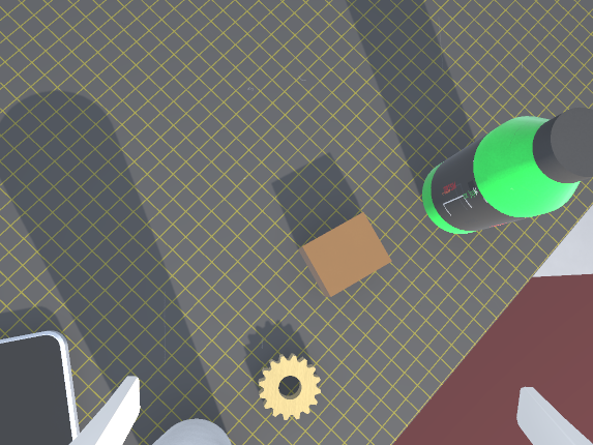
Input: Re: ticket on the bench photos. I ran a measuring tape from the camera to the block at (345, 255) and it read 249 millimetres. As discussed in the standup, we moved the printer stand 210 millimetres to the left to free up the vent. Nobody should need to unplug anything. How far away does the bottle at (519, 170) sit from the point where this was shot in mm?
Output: 194 millimetres
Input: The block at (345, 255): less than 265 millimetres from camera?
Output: yes
